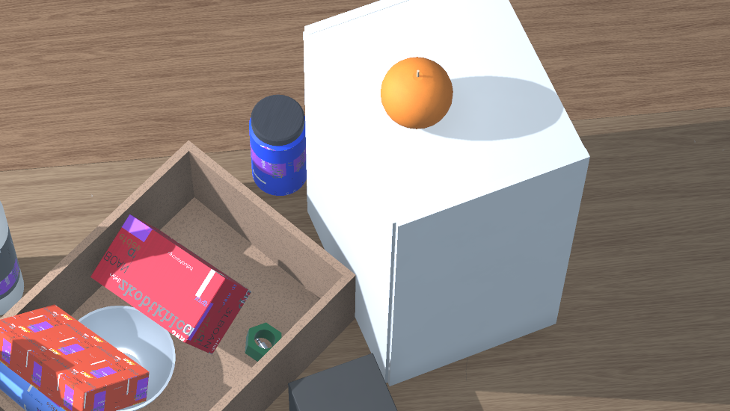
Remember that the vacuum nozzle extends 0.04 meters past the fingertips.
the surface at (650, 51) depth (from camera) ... 3.91 meters
